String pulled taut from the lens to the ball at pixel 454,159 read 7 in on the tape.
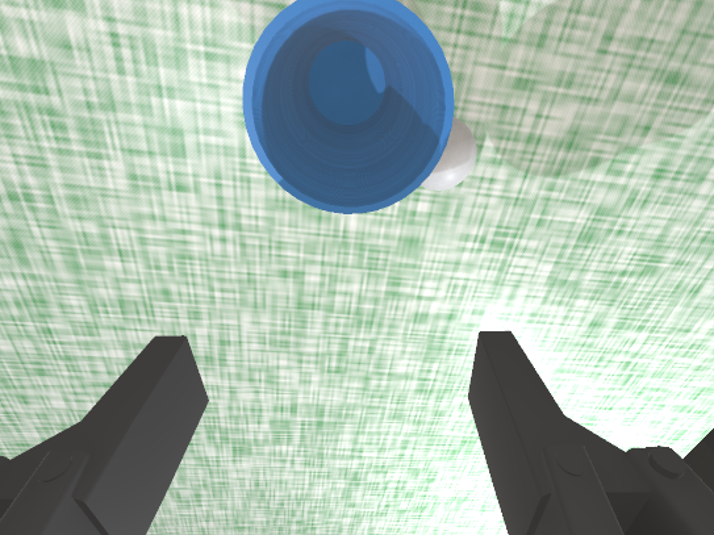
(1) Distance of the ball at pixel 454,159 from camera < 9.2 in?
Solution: Yep
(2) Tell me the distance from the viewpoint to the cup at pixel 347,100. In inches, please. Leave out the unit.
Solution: 7.7
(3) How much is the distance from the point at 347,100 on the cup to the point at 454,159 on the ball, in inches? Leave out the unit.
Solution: 2.6
